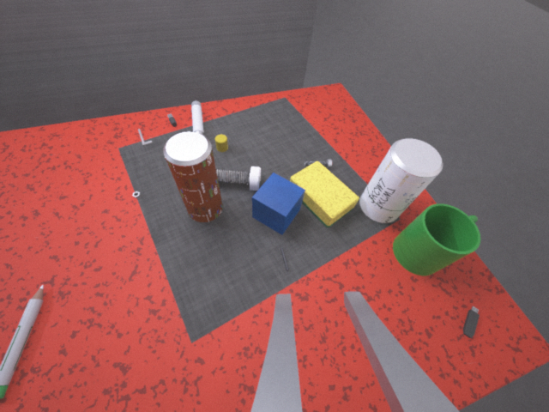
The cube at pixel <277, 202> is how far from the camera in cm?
34.9
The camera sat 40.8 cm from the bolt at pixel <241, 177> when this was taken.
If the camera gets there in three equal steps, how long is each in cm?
13.6
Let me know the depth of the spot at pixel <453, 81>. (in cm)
219
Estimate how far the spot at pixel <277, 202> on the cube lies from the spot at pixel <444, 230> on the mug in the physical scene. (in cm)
24.1
